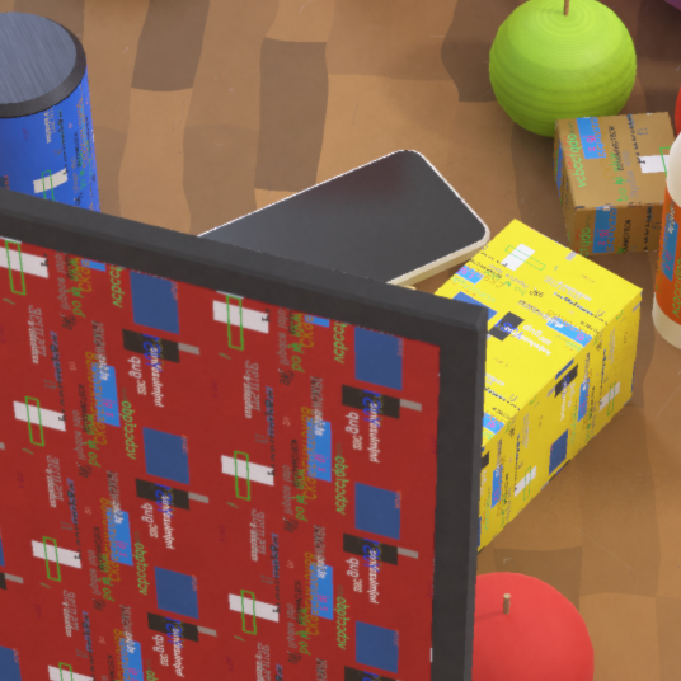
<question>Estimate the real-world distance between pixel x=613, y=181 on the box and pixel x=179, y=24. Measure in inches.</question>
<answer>Around 9.9 inches.</answer>
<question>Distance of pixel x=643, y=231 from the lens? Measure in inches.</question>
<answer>Around 53.1 inches.</answer>
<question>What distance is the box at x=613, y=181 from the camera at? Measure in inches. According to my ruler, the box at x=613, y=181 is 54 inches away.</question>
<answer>54 inches.</answer>
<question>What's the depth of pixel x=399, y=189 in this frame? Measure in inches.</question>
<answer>Around 55.2 inches.</answer>
